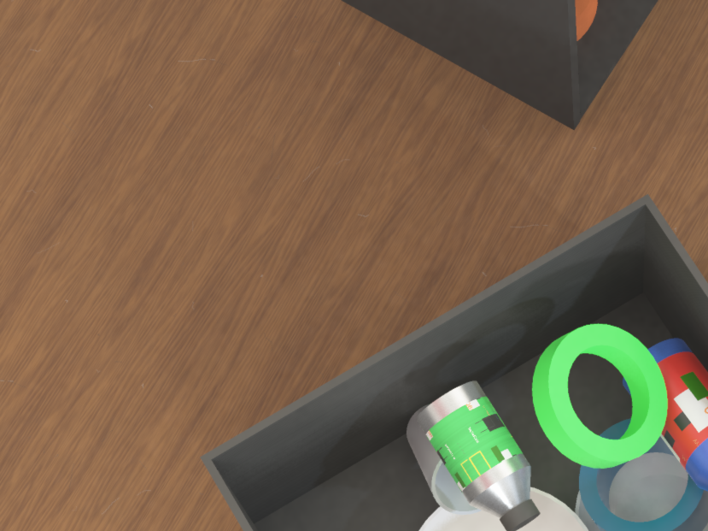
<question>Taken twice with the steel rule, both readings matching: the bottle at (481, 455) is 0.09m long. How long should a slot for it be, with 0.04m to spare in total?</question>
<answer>Going by the figure you gave, it's 0.13m.</answer>
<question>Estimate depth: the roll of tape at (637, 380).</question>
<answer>1.42m from the camera.</answer>
